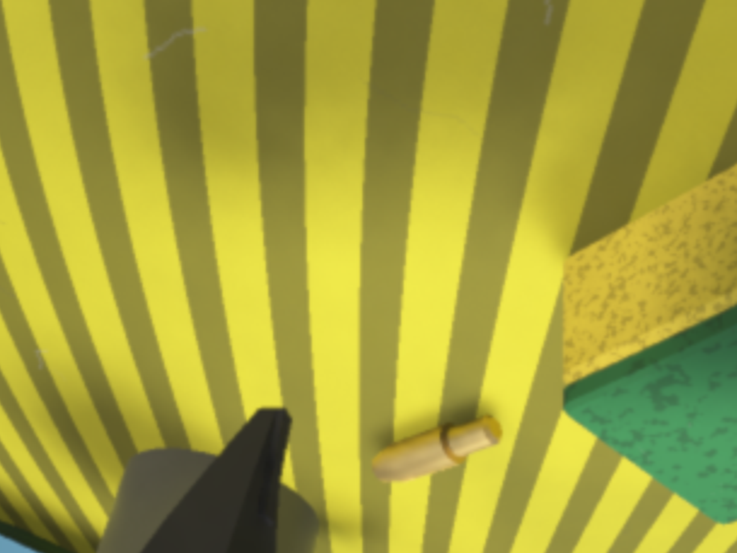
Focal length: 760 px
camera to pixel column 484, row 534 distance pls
251 millimeters
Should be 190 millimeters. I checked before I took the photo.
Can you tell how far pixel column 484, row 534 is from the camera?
190 millimeters
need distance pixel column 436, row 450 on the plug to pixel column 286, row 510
53 millimeters
